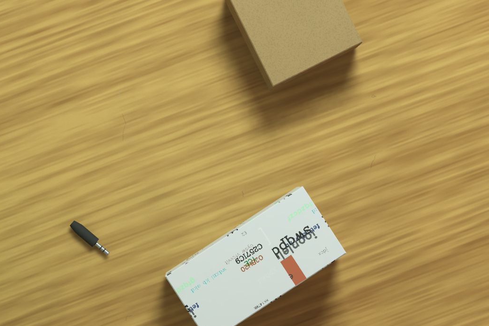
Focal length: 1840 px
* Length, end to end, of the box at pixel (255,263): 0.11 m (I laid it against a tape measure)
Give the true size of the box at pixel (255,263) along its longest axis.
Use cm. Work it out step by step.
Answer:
Real size = 11.0 cm (your figure)
Answer: 11.0 cm
